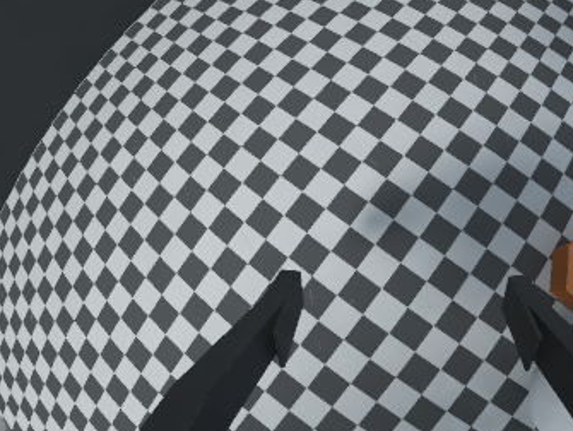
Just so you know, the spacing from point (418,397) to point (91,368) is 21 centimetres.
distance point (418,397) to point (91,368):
21 centimetres
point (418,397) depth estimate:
16 centimetres
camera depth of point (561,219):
16 centimetres
